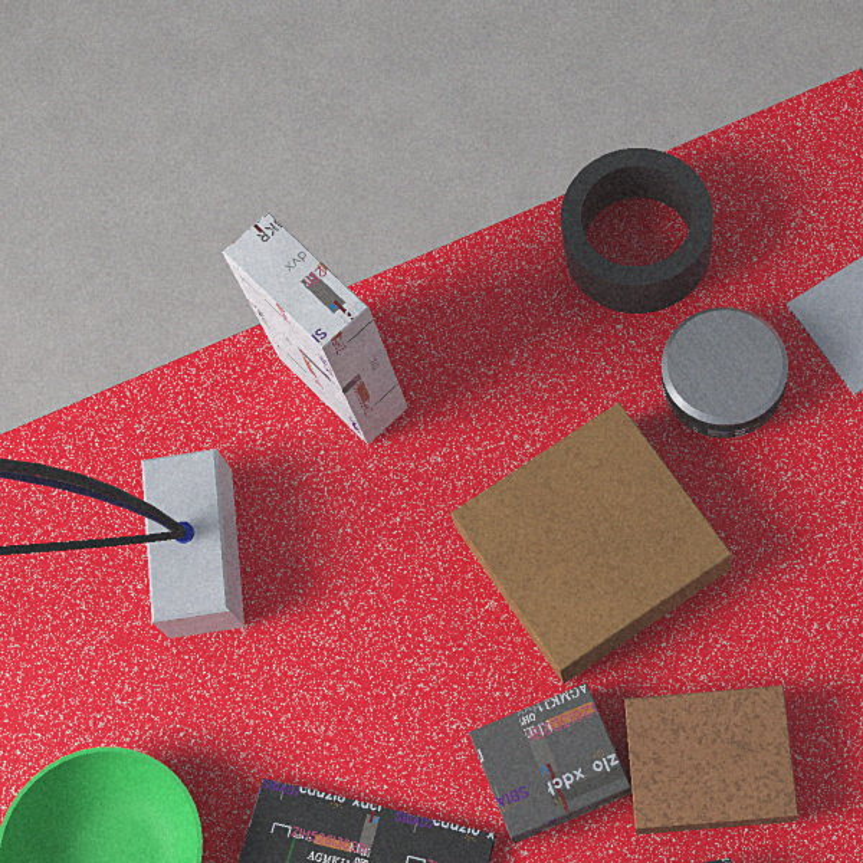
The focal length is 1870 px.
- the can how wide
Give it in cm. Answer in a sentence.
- My estimate is 8.3 centimetres.
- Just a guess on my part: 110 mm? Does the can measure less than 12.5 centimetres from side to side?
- Yes
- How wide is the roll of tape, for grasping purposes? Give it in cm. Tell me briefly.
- Close to 10.2 centimetres.
